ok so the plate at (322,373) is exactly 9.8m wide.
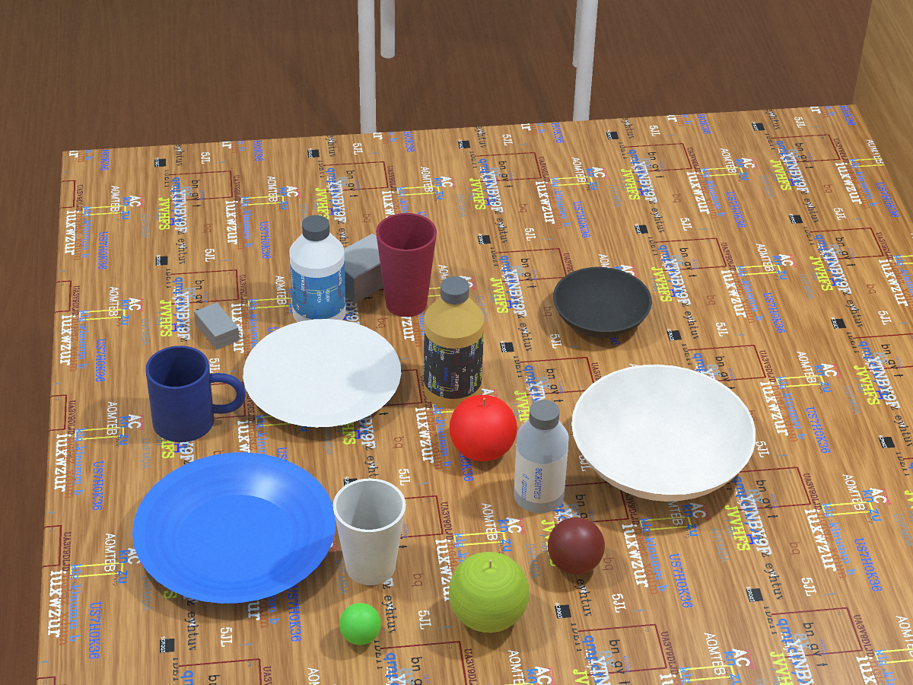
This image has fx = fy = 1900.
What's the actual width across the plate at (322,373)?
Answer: Roughly 0.17m. The 9.8m figure must have the wrong number or unit.
